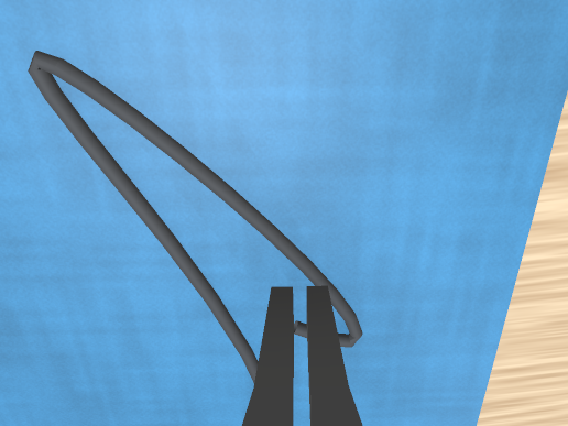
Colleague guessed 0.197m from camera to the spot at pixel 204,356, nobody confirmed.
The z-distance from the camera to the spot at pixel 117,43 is 0.106m.
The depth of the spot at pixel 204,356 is 0.157m.
